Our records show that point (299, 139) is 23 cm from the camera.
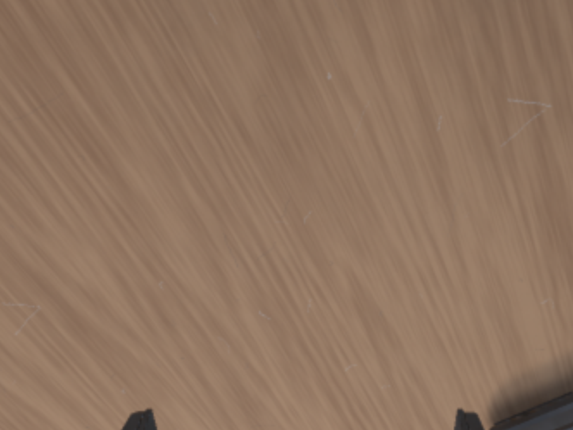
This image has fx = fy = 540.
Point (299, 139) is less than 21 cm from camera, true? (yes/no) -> no
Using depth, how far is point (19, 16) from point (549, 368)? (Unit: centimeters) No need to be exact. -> about 30 cm
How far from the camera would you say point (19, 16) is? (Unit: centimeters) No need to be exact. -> about 22 cm
